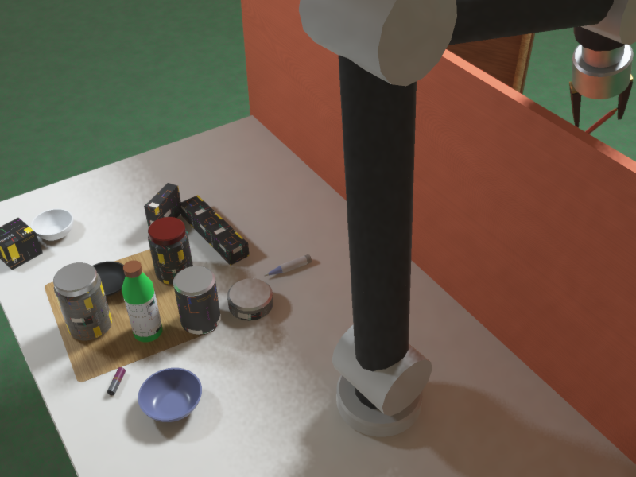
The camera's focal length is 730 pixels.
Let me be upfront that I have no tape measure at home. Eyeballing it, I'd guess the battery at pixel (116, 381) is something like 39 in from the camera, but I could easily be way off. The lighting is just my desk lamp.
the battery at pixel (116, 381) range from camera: 48.7 in.
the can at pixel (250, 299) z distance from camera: 53.1 in.
